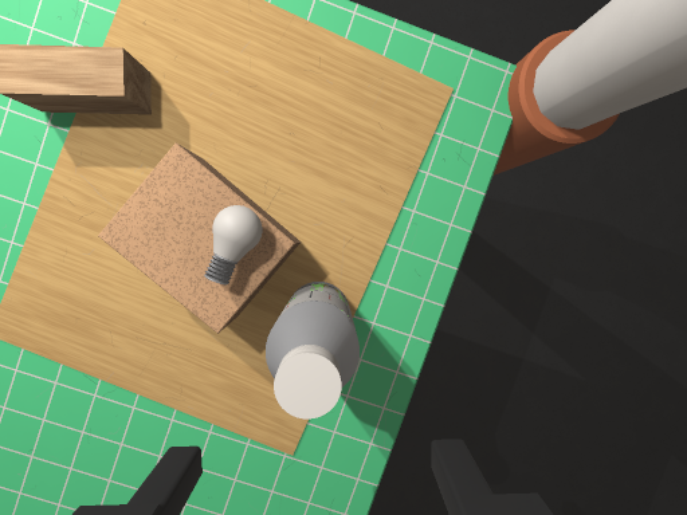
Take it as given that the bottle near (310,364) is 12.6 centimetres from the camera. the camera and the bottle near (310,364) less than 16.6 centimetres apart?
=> Yes.
